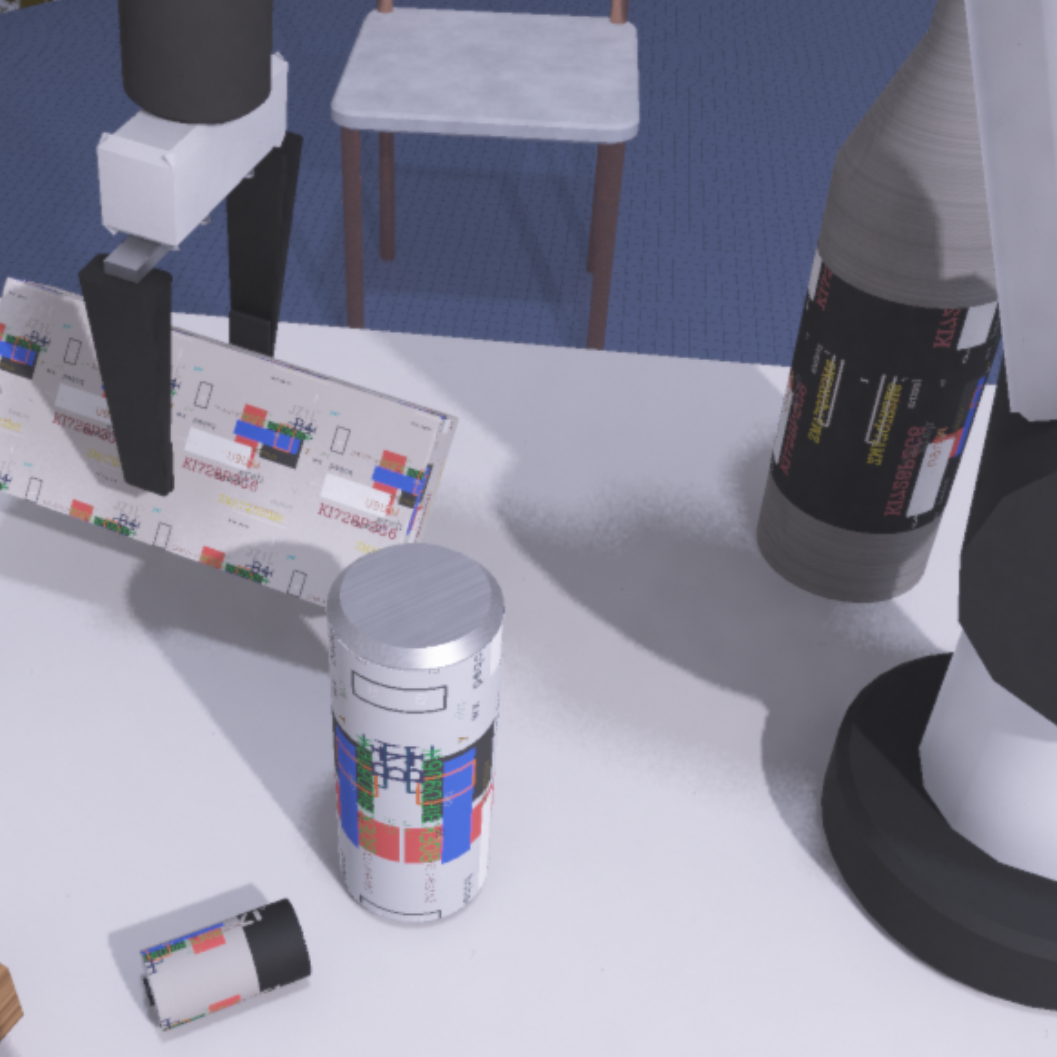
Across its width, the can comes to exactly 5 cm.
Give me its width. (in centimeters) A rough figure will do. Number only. 5
